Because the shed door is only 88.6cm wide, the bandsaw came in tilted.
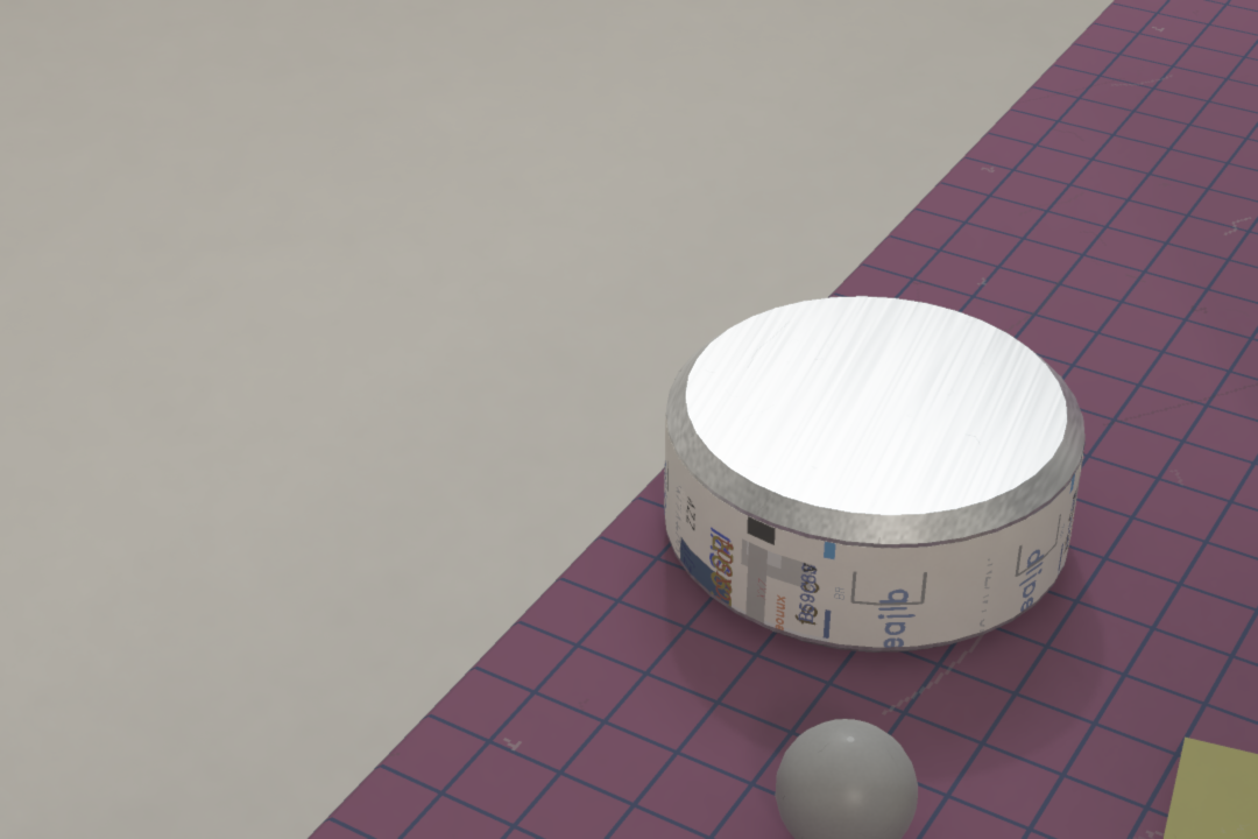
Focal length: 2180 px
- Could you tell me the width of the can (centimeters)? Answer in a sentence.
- The can measures 8.2 centimetres across.
